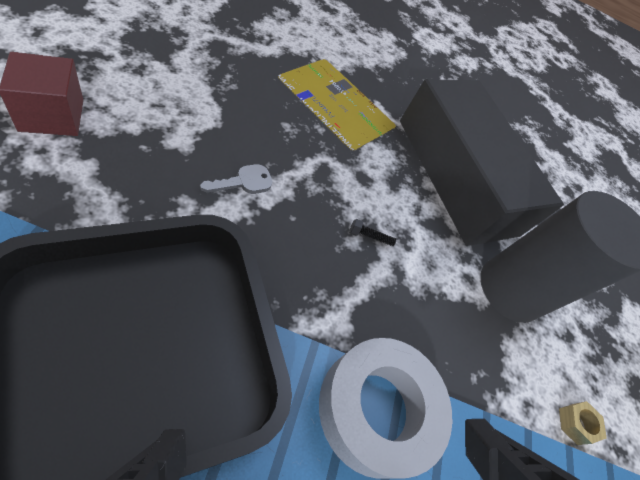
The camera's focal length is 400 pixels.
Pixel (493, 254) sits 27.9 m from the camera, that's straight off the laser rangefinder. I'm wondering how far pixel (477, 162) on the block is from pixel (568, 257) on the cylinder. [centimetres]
About 8.1 cm
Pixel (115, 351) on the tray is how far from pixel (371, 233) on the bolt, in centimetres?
About 15.2 cm
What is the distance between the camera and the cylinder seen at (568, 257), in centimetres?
About 20.5 cm
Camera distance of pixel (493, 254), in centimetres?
It looks closer to 27.9 cm, so I'd double-check that 27.9 m.
